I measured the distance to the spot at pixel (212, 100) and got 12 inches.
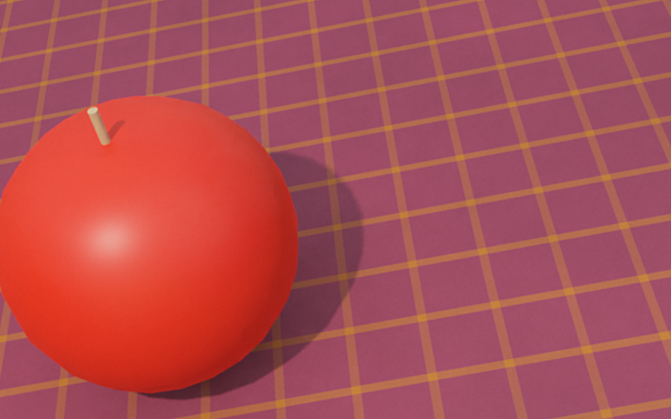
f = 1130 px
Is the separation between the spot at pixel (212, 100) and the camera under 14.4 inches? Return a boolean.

True

